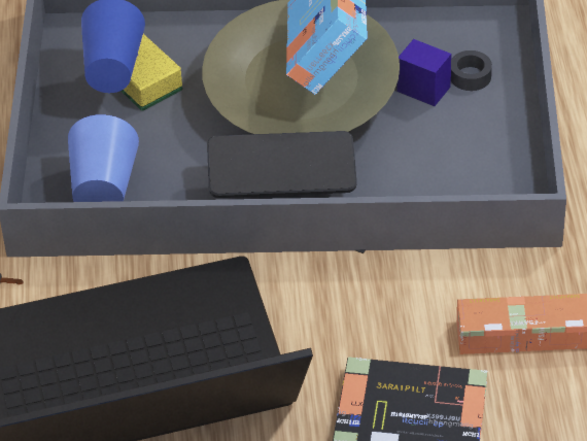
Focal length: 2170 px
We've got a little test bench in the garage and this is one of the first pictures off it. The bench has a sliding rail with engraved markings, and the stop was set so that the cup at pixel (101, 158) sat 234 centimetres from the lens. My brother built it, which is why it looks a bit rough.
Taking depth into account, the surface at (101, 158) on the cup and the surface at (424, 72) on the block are 38 centimetres apart.
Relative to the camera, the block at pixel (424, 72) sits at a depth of 245 centimetres.
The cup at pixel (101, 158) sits 234 centimetres from the camera.
